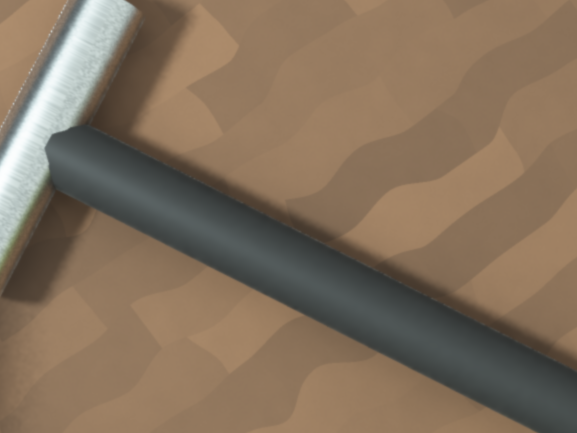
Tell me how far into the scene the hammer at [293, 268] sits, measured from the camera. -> I'd estimate 676 mm.
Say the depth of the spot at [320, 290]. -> It's roughly 675 mm from the lens.
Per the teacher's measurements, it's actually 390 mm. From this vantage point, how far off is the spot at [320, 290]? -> 390 mm, going by the figure you gave.
